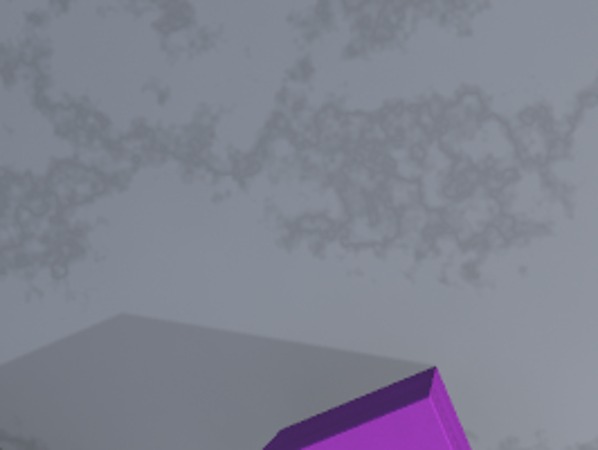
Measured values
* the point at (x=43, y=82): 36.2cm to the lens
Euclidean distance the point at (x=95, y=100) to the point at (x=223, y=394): 11.6cm
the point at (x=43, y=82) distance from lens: 36.2cm
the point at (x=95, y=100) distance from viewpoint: 35.9cm
